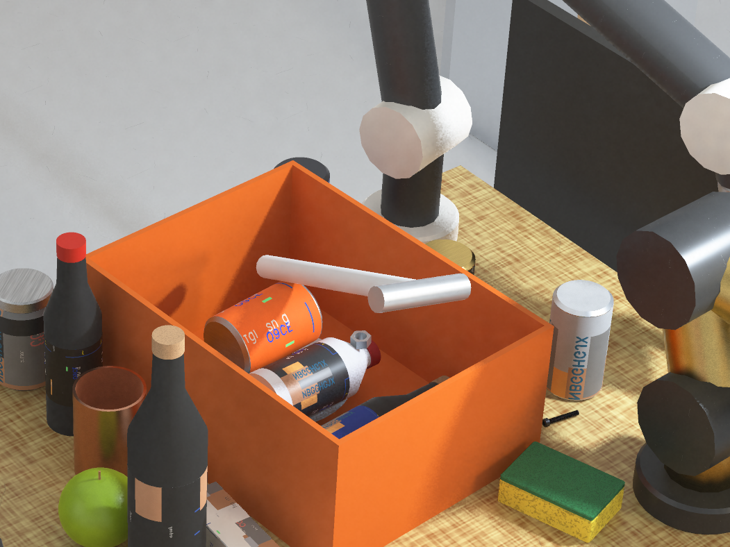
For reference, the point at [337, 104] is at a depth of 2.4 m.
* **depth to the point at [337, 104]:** 2.4 m
